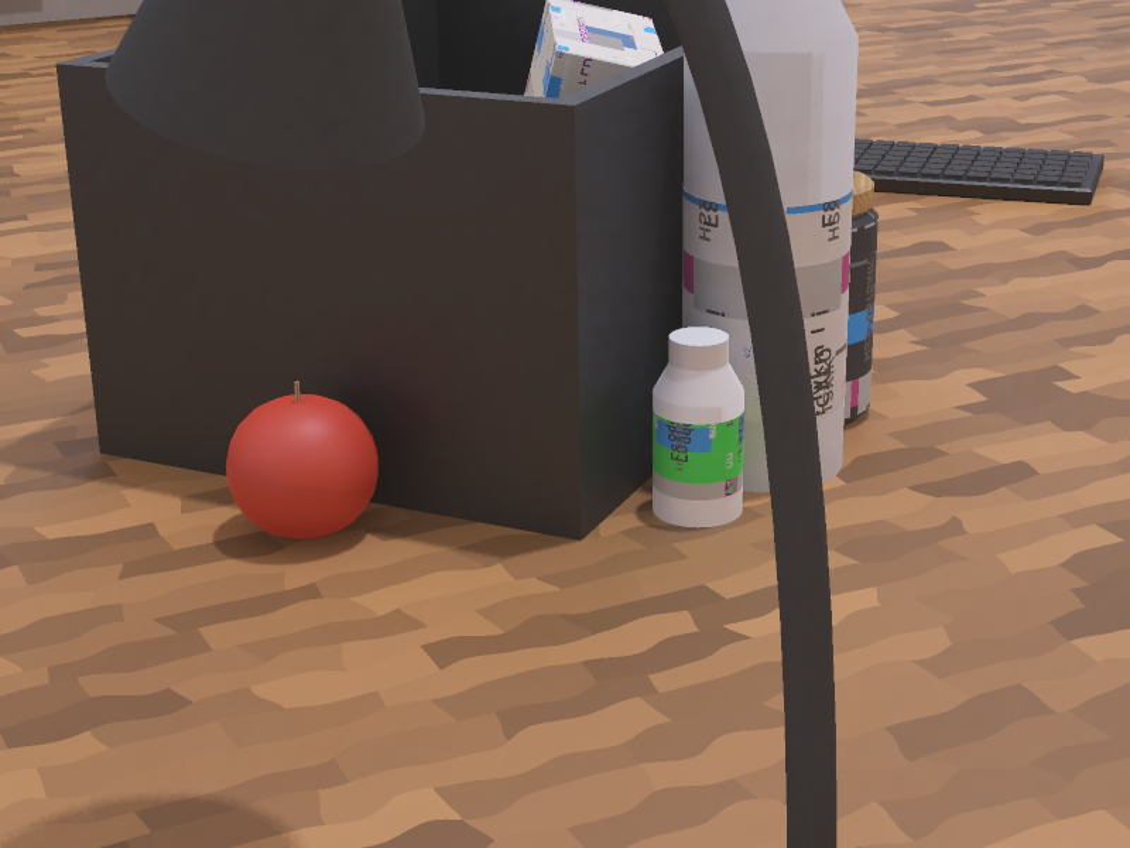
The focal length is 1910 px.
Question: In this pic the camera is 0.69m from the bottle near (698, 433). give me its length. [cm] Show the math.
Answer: Distance = 69.0 cm, as given
Edges: (698, 327), (698, 526)
Span in the image = 526 - 327 = 199 px
Real span = distance * span in the image / focal length = 69.0 * 199 / 1910 = 7.2 cm
